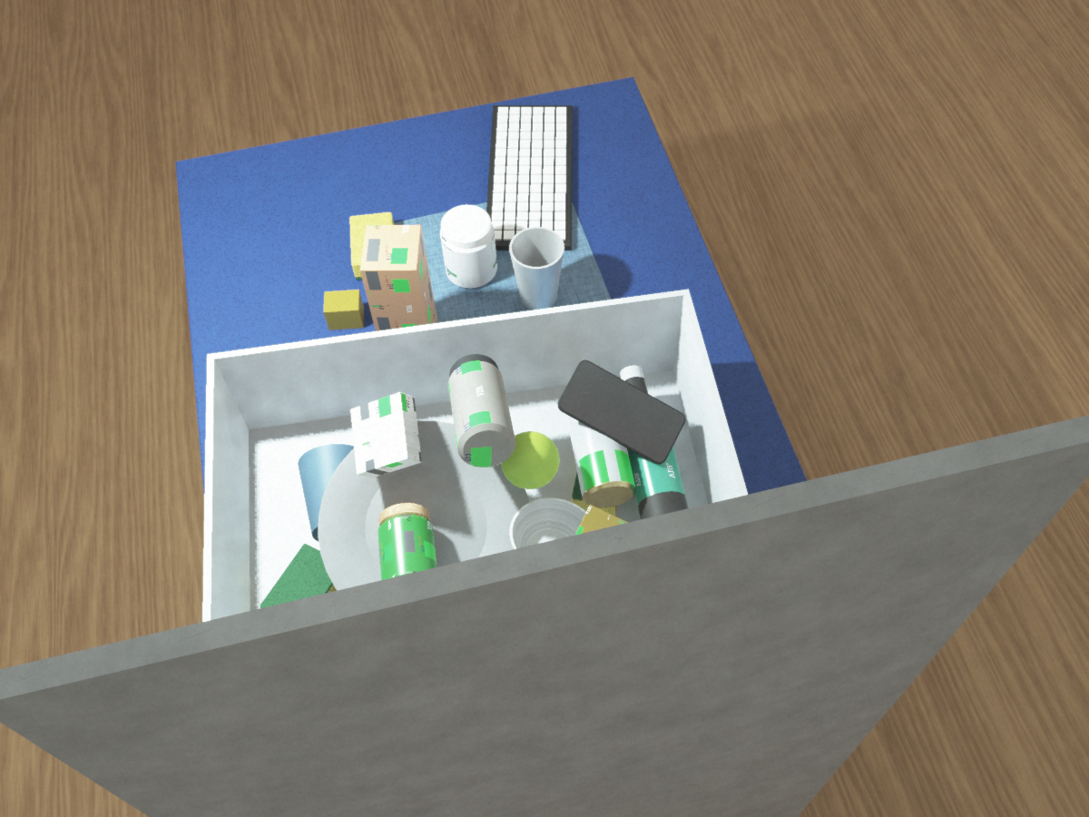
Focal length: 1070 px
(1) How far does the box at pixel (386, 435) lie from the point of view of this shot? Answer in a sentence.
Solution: The z-distance from the camera to the box at pixel (386, 435) is 1.25 m.
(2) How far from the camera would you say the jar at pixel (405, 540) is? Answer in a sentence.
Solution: The jar at pixel (405, 540) has a depth from the camera of 1.22 m.
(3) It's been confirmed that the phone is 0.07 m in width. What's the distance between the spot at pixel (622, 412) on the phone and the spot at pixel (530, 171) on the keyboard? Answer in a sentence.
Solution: Taking depth into account, the spot at pixel (622, 412) on the phone and the spot at pixel (530, 171) on the keyboard are 0.53 m apart.
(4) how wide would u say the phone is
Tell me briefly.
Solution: The true width of the phone is 0.07 m.
